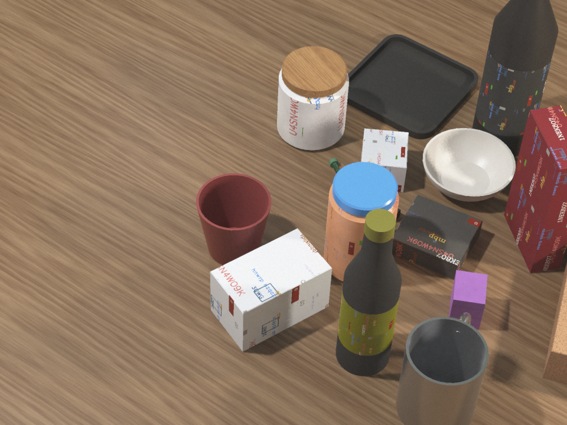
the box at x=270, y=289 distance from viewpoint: 1.43 meters
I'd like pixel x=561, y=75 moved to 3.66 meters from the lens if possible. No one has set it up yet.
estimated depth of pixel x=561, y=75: 1.76 meters
